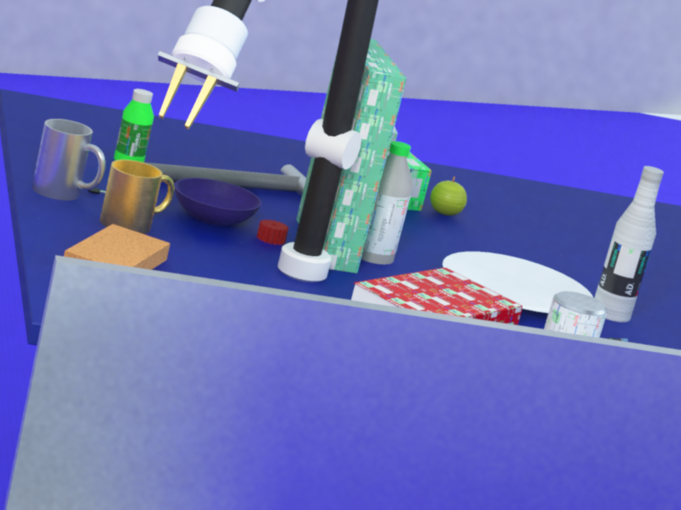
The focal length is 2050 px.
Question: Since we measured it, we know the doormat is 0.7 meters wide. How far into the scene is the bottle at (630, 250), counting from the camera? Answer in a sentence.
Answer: The bottle at (630, 250) sits about 3 meters away.

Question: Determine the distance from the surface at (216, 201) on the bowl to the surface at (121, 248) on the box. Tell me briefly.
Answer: 0.4 meters

